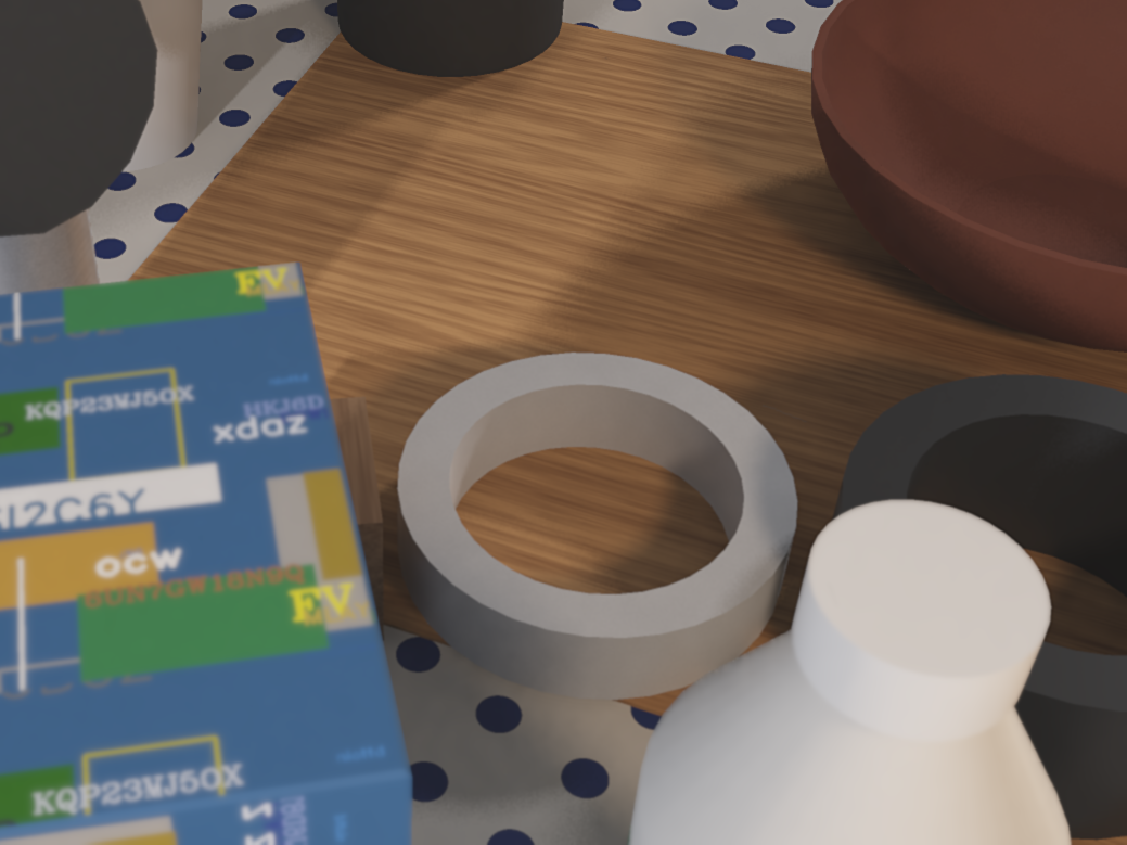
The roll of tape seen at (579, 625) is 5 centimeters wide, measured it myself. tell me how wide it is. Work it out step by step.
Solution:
Actual span = 5.0 cm (from the question)
There's nothing to calculate: the width is 5.0 cm.
